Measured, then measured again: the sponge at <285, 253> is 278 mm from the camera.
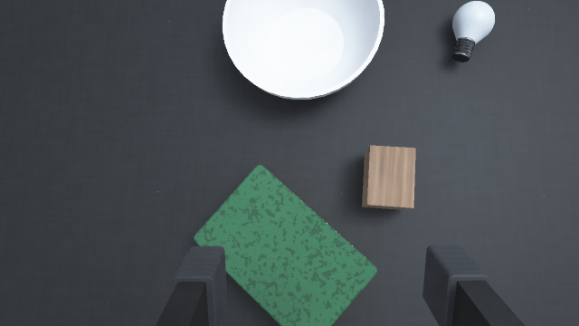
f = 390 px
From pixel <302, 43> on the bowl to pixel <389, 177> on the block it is 139 mm.
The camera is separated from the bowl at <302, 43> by 329 mm.
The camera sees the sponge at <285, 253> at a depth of 278 mm.
